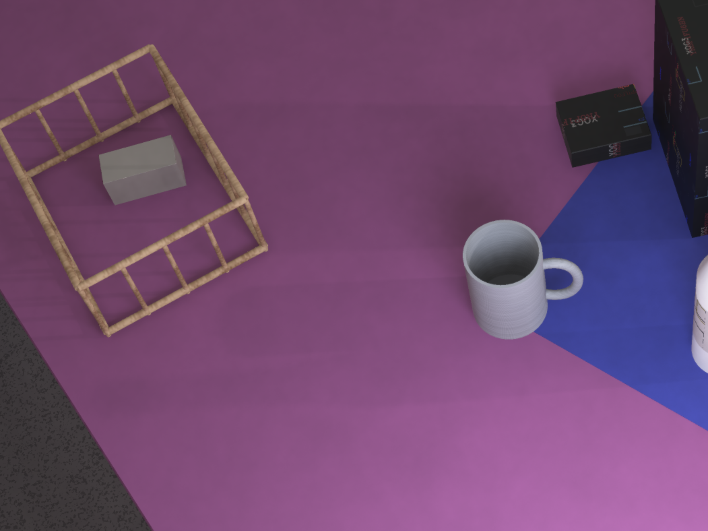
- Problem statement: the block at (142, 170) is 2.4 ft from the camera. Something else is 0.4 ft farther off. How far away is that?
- That would be 2.8 ft.
